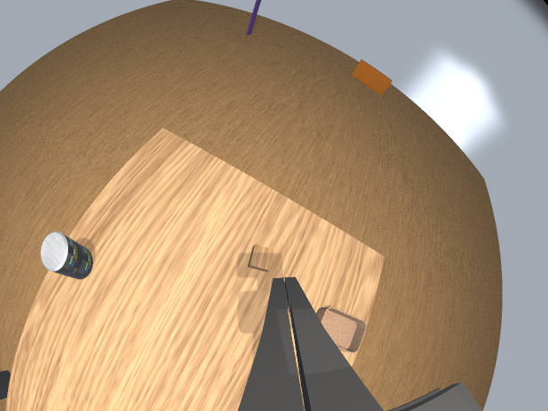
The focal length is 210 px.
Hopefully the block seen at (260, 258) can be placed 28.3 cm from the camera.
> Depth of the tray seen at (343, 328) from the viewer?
42.9 cm
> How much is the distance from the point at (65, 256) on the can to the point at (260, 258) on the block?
38 cm
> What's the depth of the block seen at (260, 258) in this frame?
42.7 cm
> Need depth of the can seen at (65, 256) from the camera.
23.1 cm
